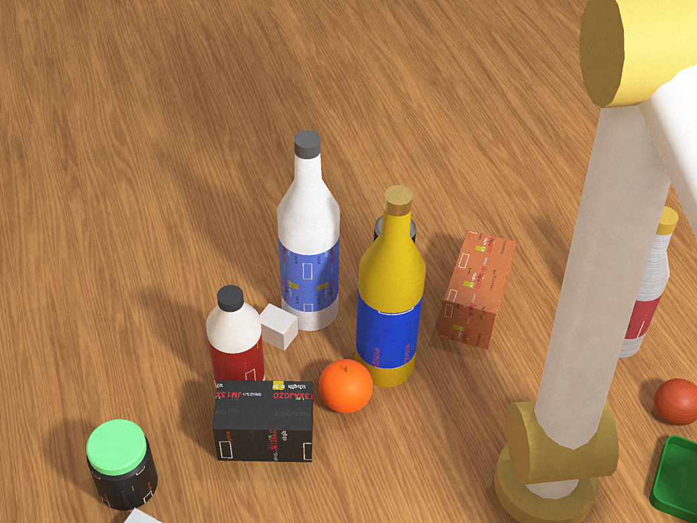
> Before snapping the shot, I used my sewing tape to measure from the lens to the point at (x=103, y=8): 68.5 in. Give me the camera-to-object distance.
68.5 in
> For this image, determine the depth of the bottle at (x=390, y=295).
about 41.6 in
